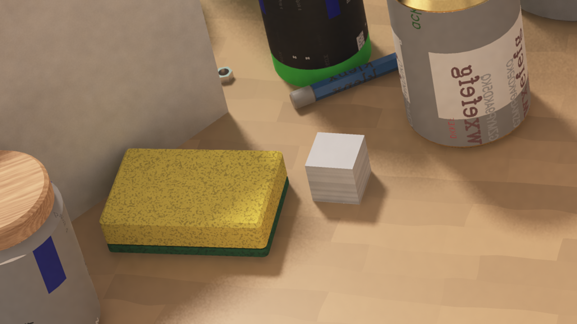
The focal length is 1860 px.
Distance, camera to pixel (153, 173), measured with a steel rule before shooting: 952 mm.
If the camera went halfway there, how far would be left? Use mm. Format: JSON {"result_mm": 476}
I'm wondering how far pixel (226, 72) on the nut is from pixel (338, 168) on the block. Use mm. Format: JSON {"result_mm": 133}
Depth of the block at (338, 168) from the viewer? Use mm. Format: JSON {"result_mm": 928}
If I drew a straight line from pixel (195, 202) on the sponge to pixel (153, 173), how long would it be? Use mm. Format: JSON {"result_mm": 35}
